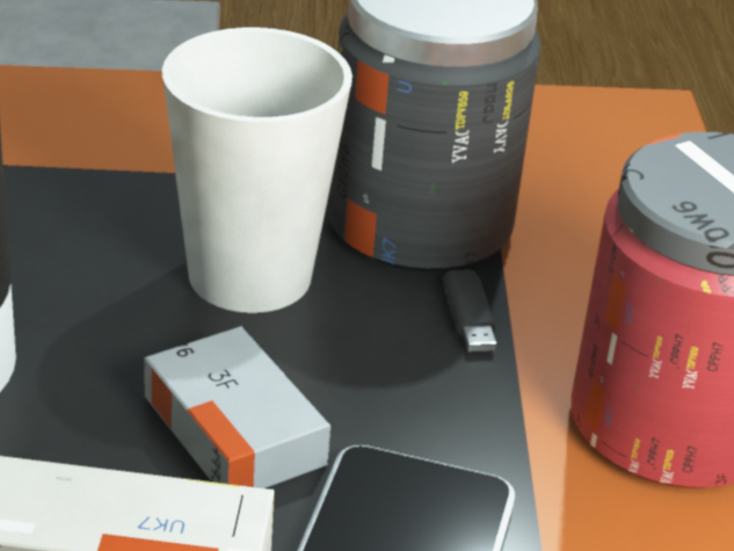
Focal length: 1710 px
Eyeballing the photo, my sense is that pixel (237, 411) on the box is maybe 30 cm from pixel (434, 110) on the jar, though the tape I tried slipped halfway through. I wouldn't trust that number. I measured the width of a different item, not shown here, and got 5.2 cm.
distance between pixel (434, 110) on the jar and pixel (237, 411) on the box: 16.1 cm
